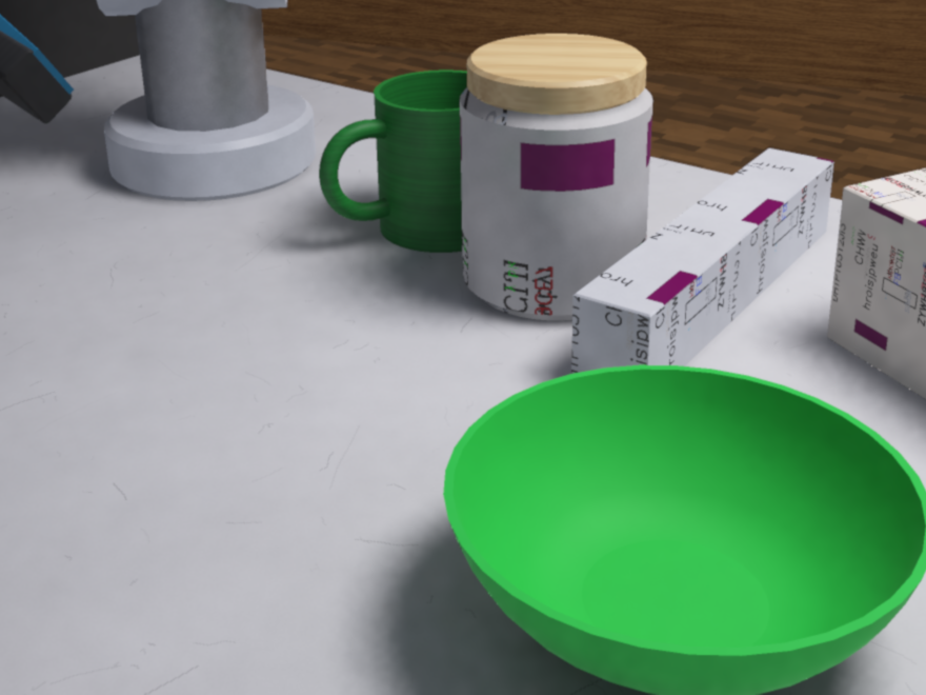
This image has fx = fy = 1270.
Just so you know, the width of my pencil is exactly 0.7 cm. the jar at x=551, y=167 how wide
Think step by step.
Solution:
Distance ≈ 58.7 cm
Opposite edges: (461, 176), (648, 176)
Span in the image = 648 - 461 = 187 px
Actual span = distance * span in the image / focal length = 58.7 * 187 / 1270 = 8.6 cm
